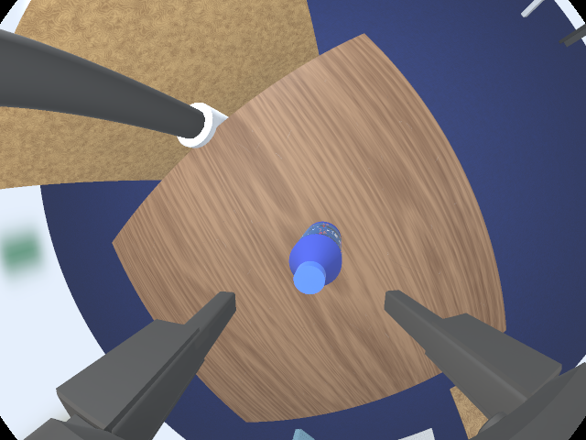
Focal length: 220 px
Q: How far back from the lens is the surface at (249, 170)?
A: 36.9 centimeters
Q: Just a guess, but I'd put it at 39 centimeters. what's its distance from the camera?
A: 36.9 centimeters
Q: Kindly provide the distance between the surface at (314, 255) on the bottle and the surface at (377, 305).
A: 22.2 centimeters
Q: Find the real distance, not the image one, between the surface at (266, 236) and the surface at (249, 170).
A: 12 centimeters
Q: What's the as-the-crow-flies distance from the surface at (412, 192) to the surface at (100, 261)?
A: 292.7 centimeters
